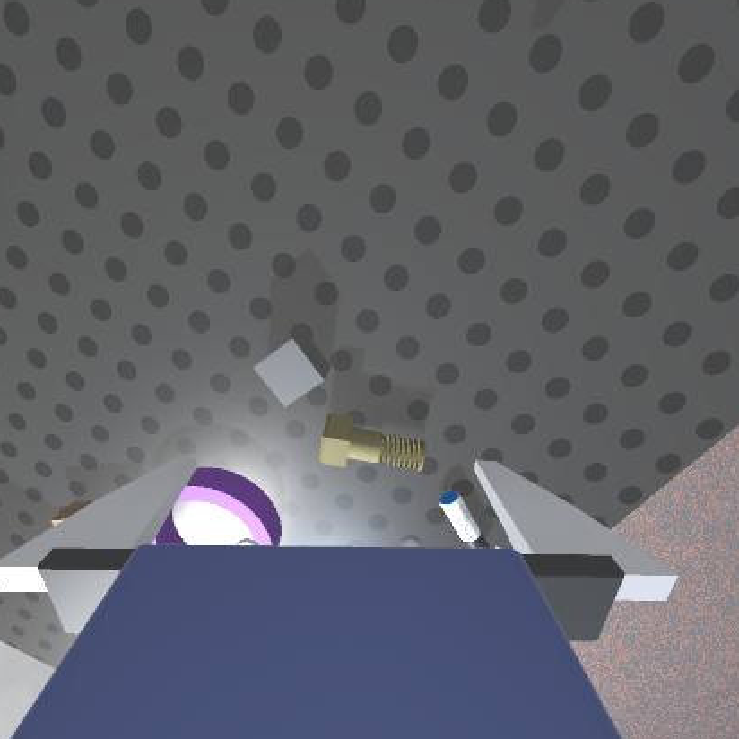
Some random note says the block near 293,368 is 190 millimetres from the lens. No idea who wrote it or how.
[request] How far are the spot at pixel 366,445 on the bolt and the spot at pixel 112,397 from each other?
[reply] About 184 millimetres.
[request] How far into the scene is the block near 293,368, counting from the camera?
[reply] About 205 millimetres.
